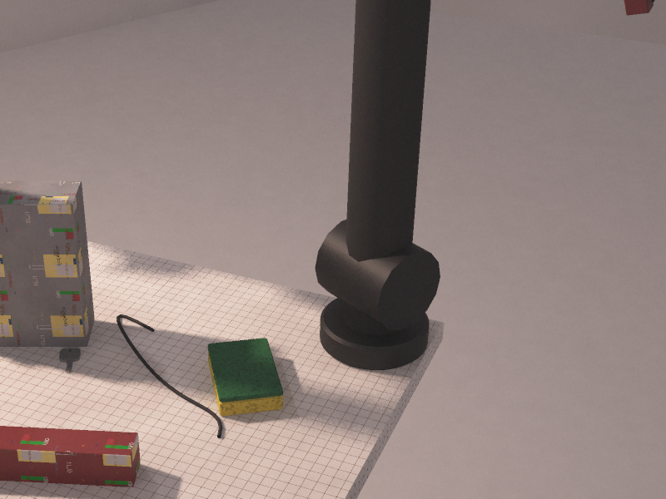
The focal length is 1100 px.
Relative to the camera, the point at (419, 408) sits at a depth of 275.2cm.
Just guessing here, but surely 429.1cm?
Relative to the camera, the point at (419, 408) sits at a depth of 275.2cm.
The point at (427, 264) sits 132.6cm from the camera.
